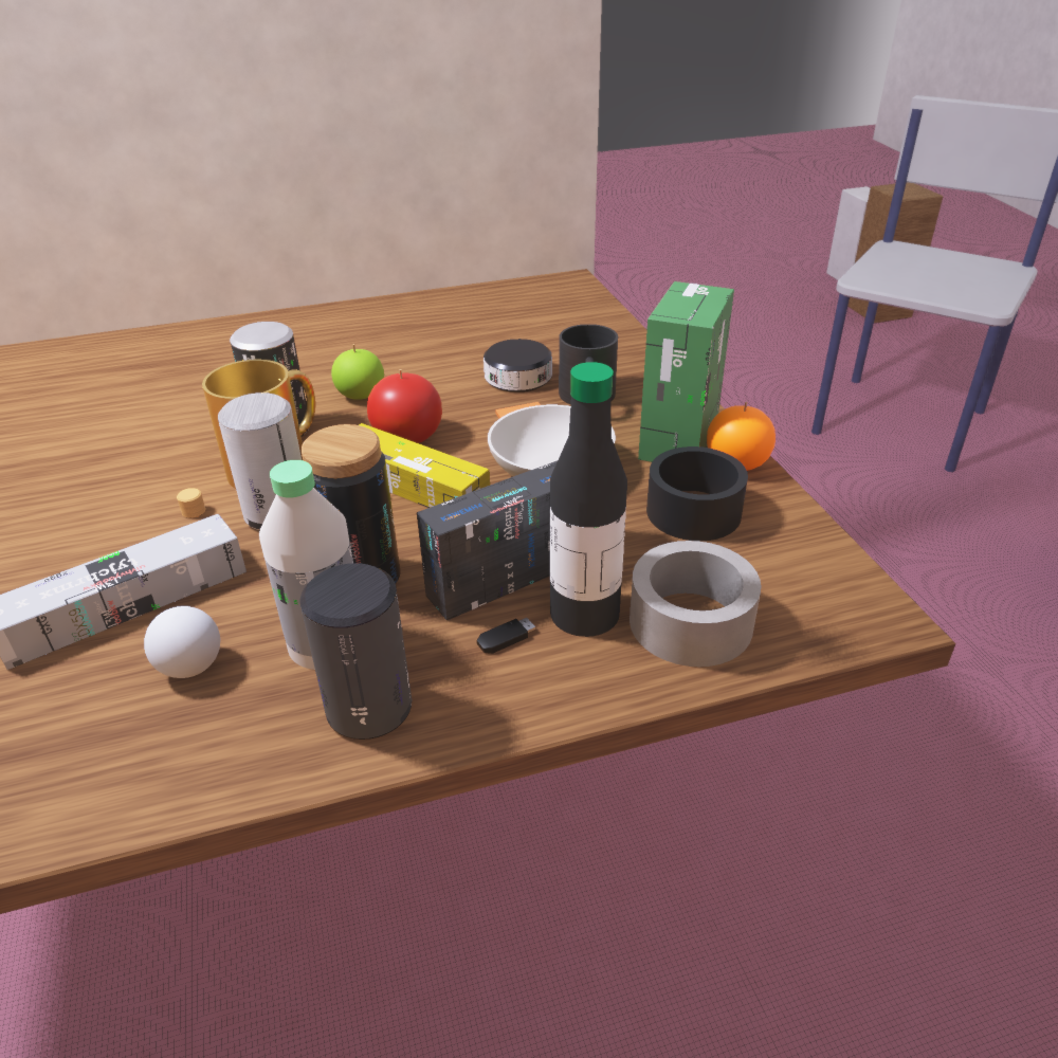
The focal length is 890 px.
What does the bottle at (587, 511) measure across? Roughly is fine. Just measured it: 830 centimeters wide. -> I think there's been a mix-up: it looks like 6 centimeters, not 830 centimeters.
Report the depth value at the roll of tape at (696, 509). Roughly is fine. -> 83 centimeters
